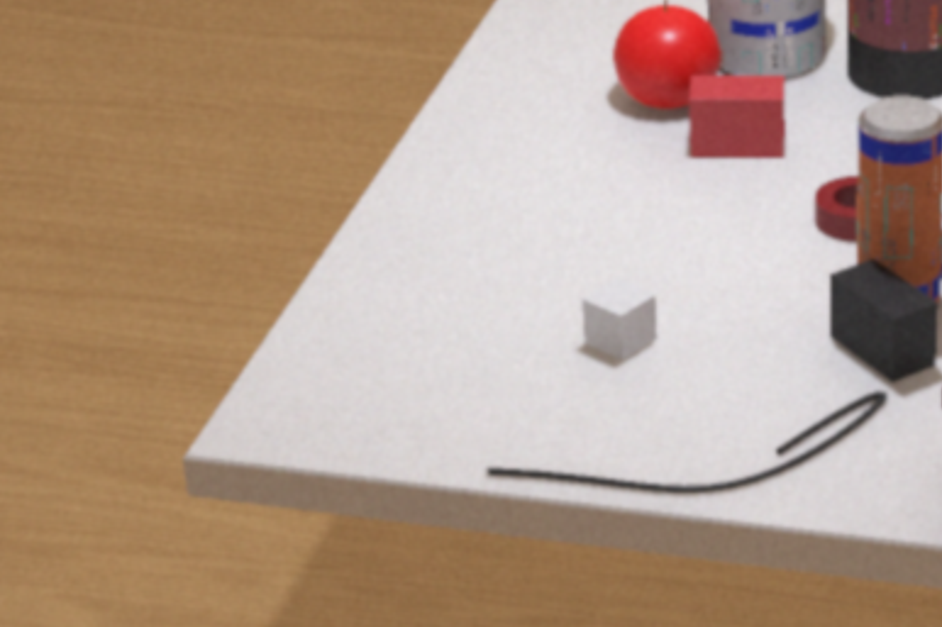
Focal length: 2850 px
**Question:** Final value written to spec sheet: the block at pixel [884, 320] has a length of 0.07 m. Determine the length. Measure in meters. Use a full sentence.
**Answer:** The overall length of the block at pixel [884, 320] works out to 0.07 m.

